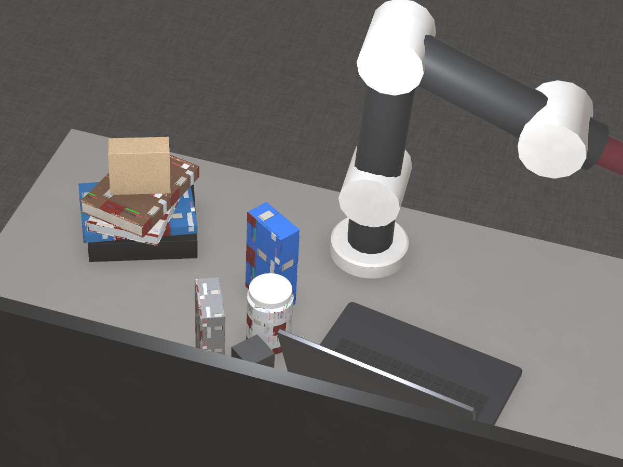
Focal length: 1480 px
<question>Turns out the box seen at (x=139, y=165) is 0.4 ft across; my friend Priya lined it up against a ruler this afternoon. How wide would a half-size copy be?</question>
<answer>0.2 ft</answer>
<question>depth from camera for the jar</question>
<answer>9.3 ft</answer>
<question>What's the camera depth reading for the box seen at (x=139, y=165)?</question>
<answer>9.8 ft</answer>
